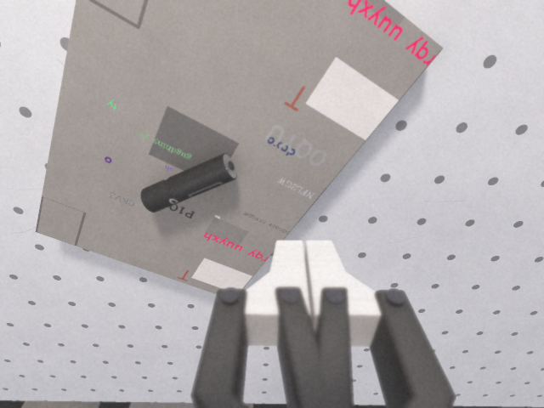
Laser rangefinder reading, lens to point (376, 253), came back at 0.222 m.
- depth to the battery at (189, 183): 0.152 m
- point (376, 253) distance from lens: 0.222 m
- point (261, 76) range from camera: 0.135 m
